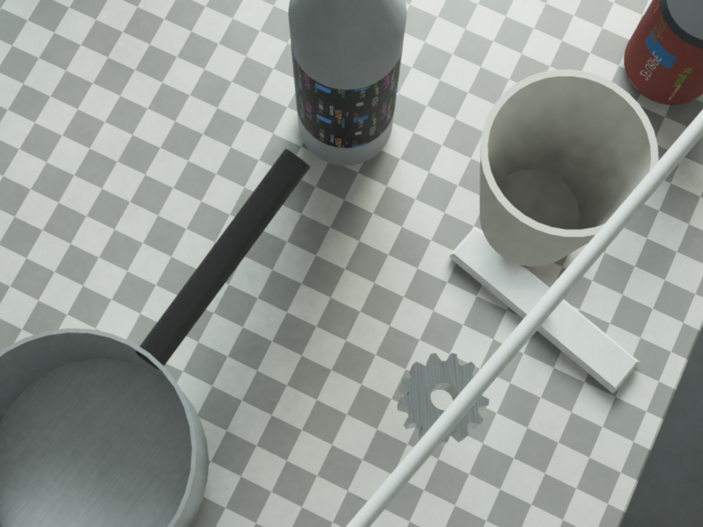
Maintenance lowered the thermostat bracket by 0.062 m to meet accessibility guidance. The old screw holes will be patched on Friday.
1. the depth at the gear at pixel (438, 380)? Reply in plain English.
The distance from the camera to the gear at pixel (438, 380) is 0.416 m.
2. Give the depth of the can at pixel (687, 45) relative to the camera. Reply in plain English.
The depth of the can at pixel (687, 45) is 0.796 m.
